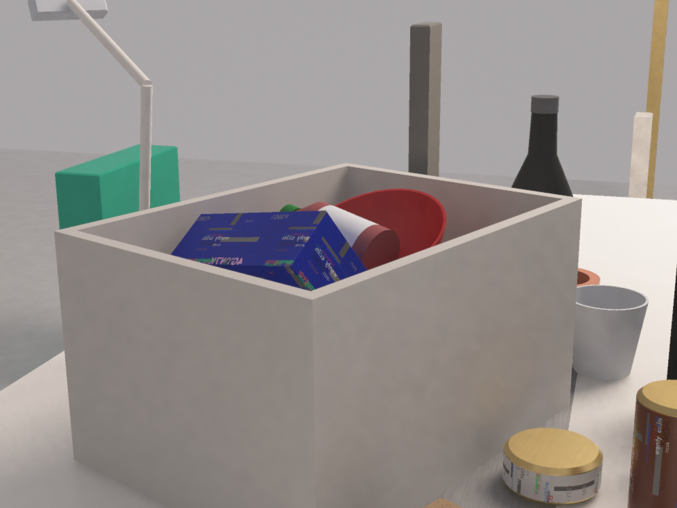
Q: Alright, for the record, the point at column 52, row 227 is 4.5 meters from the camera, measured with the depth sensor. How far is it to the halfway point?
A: 2.25 meters
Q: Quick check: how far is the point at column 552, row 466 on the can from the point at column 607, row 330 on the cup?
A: 0.278 meters
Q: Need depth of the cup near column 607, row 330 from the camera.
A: 1.084 meters
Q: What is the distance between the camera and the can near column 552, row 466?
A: 0.847 meters
